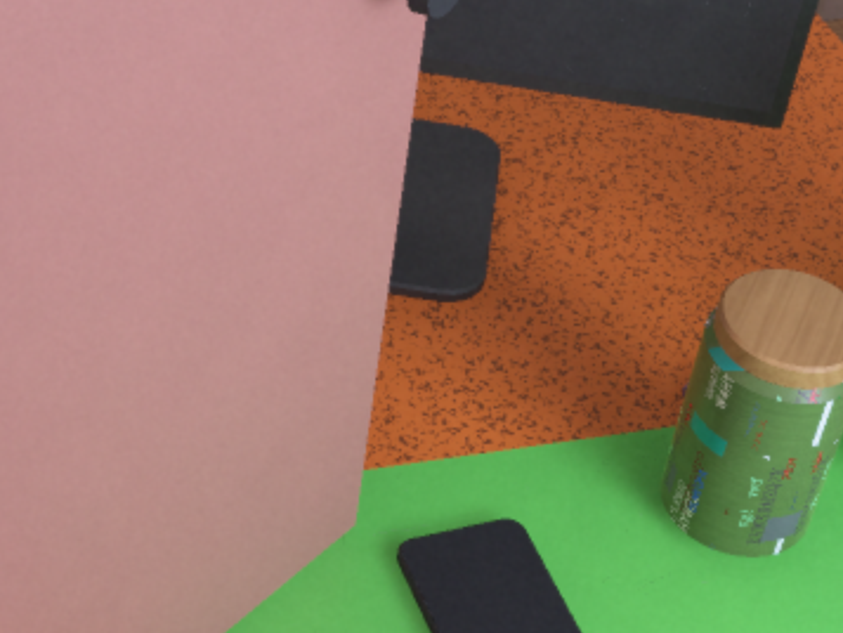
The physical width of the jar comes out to 80 mm.
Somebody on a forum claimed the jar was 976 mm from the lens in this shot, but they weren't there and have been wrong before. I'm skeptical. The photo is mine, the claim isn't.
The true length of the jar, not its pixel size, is 154 mm.
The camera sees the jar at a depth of 962 mm.
